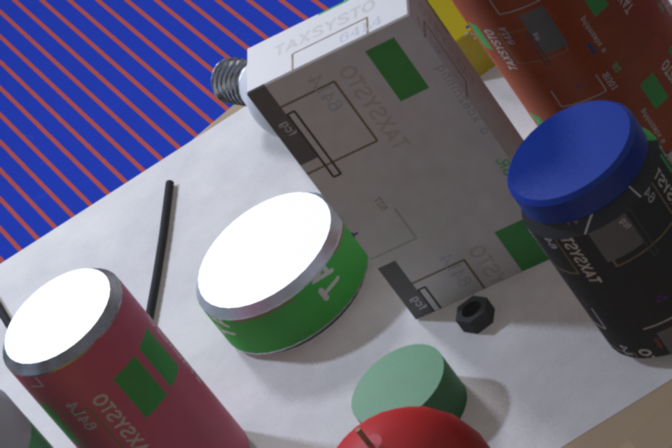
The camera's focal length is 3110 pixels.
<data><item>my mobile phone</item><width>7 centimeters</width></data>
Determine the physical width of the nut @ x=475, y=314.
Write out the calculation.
Depth ≈ 146.9 cm
Edge pixels: (460, 326), (490, 303)
Apparent size = sqrt((490 - 460)^2 + (326 - 303)^2) = 38 px
Real size = depth * apparent size / focal length = 146.9 * 38 / 3110 = 1.8 cm
